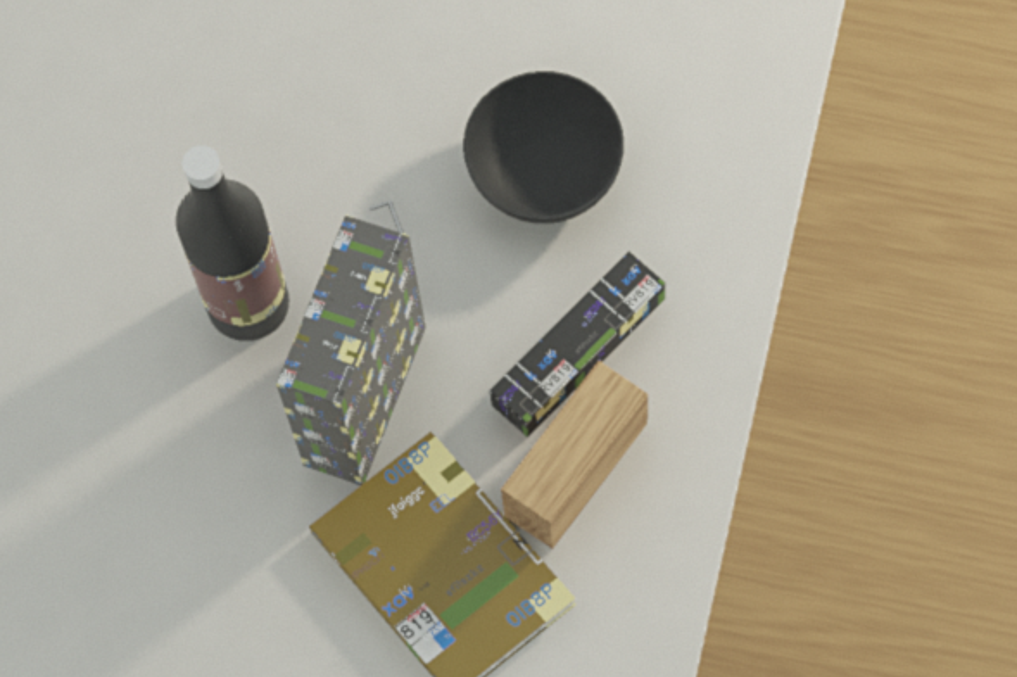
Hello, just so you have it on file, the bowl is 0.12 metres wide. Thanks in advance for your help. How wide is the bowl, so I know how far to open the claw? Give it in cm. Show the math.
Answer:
True span = 12.0 cm (from the question)
No estimate is needed, so the answer is 12.0 cm.
